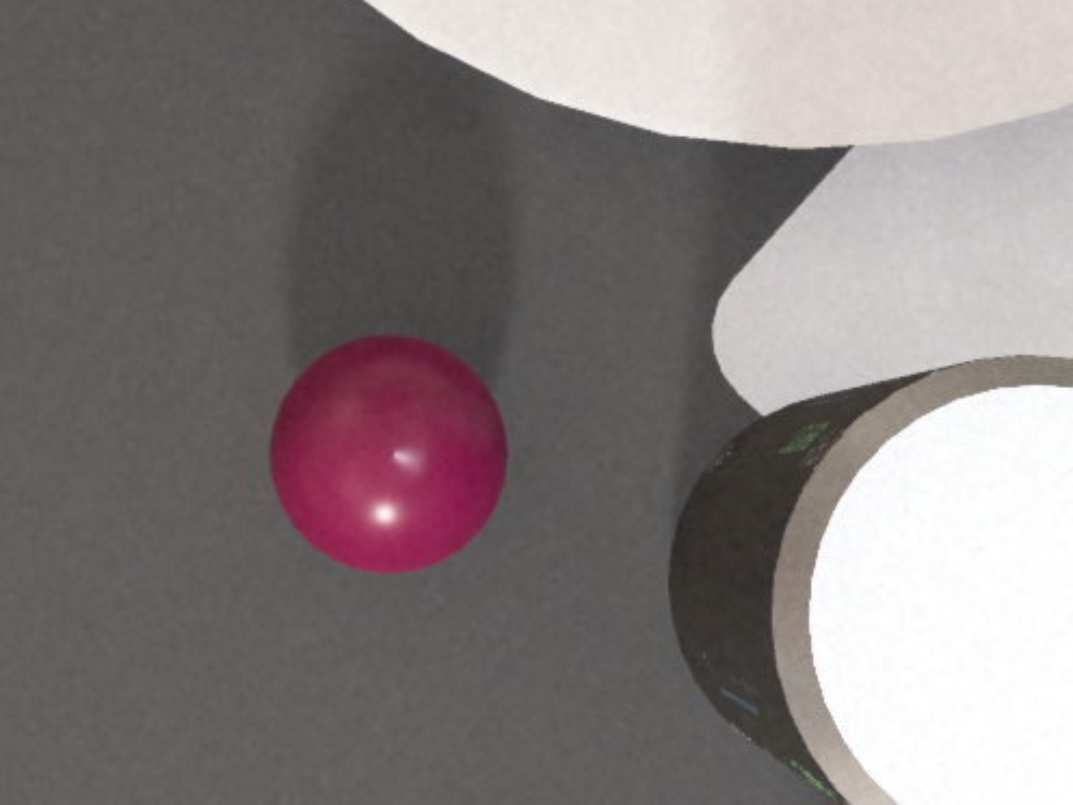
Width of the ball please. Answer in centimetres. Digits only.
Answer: 3.9
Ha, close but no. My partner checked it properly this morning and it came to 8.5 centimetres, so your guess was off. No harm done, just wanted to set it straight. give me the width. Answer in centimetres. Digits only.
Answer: 8.5
